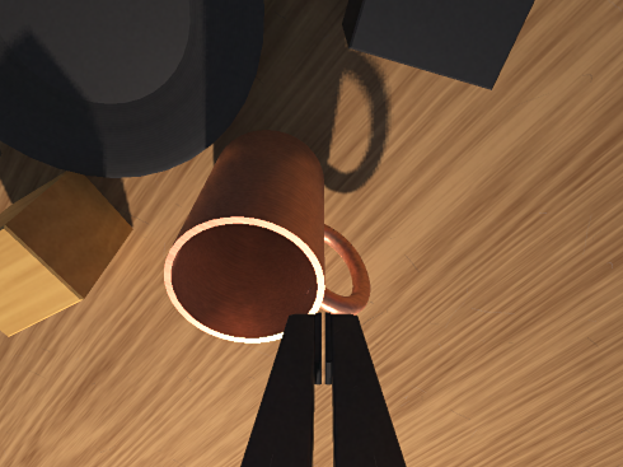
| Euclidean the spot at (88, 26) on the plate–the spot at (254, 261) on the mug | 0.155 m |
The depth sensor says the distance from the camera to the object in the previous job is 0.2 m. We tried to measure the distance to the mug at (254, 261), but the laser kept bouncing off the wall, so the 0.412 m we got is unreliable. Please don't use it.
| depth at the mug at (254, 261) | 0.259 m |
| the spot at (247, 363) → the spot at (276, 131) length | 0.205 m |
